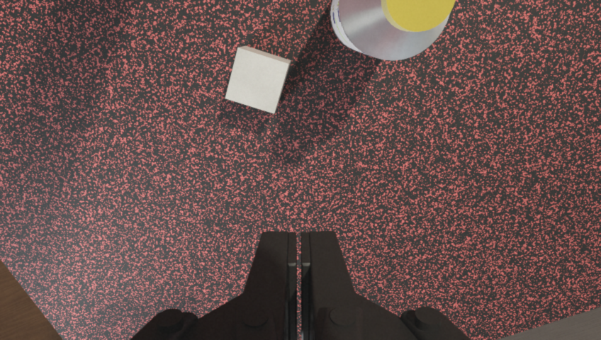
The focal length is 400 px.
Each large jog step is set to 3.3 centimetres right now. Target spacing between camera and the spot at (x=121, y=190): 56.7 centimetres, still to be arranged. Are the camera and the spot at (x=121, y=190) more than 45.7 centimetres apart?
No
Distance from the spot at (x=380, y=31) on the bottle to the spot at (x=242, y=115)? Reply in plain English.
That's roughly 18.4 centimetres.
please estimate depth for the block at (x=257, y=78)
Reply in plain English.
30.9 centimetres or so.
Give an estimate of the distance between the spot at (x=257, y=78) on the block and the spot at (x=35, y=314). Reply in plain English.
About 126.7 centimetres apart.
